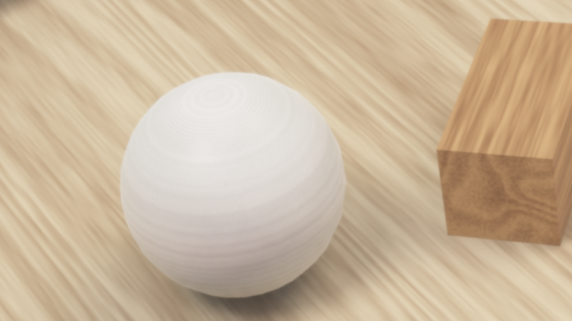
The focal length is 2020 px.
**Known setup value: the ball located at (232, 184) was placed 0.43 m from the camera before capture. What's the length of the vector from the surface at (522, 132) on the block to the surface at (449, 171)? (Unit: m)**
Straight line: 0.02 m.

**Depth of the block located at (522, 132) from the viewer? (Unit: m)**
The depth is 0.45 m.

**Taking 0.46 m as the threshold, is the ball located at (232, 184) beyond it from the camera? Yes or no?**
No.

